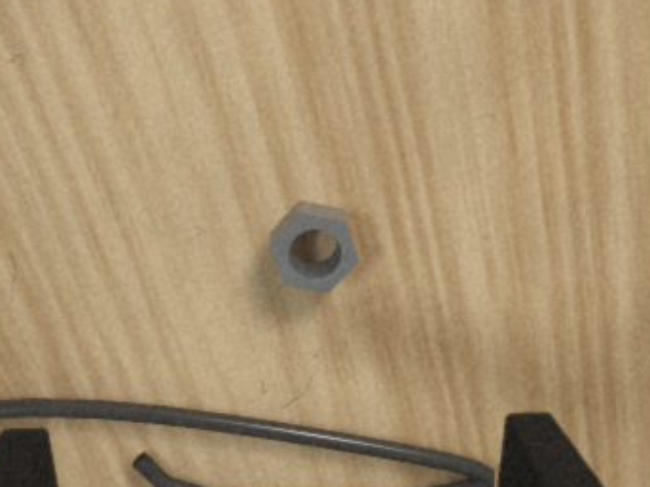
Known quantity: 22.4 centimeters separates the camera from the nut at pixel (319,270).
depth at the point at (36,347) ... 23.3 centimeters.
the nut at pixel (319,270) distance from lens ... 22.4 centimeters.
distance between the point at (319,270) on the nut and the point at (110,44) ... 8.6 centimeters.
